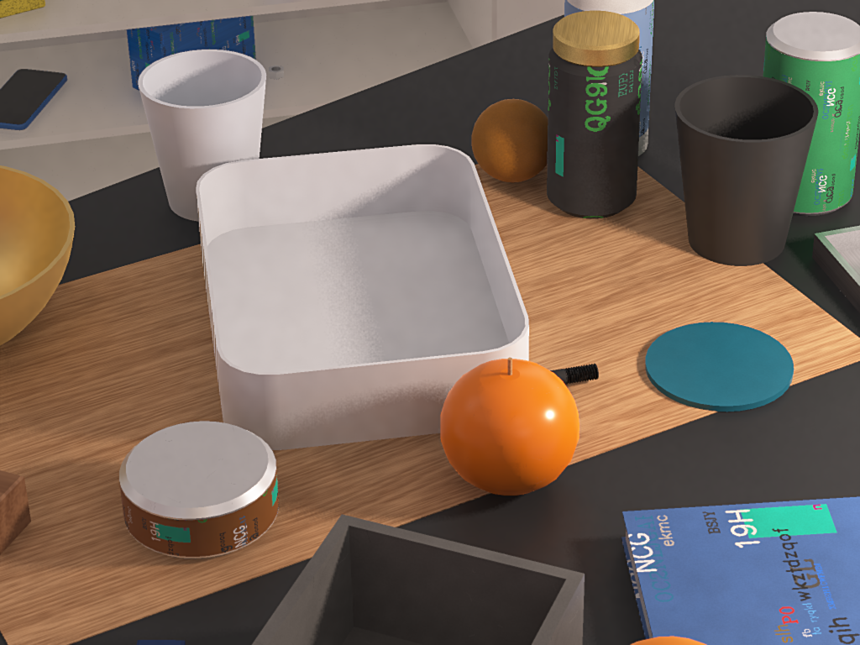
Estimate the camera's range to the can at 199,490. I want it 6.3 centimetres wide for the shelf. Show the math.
Real size ~ 8.4 cm
Endpoints: (121, 496), (277, 484)
Apparent size = sqrt((277 - 121)**2 + (496 - 484)**2) = 156 px
Focal length ~ 2160 px
Depth = focal length * real size / apparent size = 2160 * 8.4 / 156 = 116.3 cm
